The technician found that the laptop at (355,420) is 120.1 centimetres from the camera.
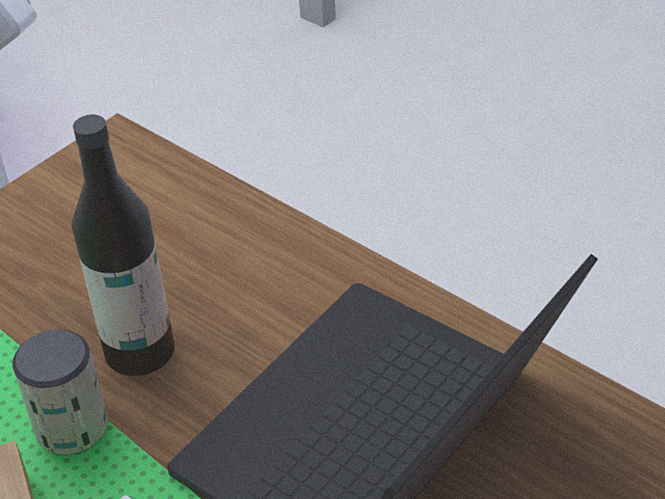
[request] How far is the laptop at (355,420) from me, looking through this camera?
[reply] That's 120.1 centimetres.
